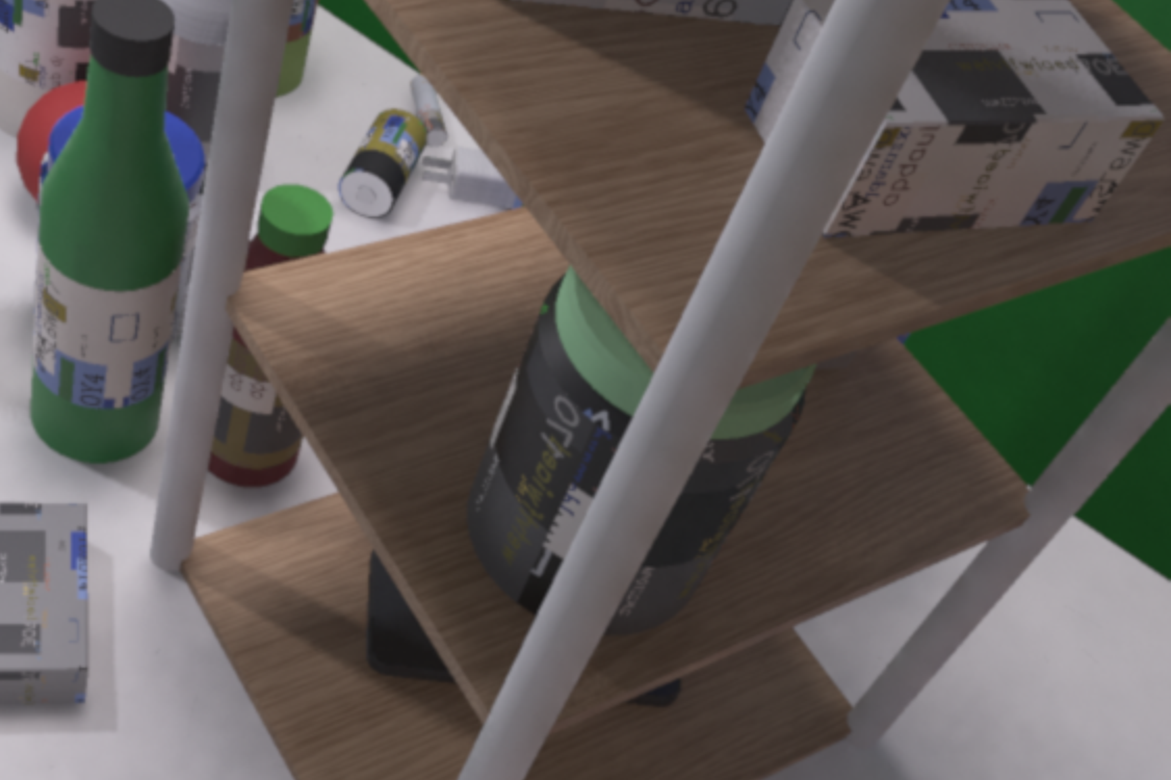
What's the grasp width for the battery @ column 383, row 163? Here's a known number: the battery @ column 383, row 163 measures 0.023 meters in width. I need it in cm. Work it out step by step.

Real size = 2.3 cm (given)
No estimate is needed, so the answer is 2.3 cm.
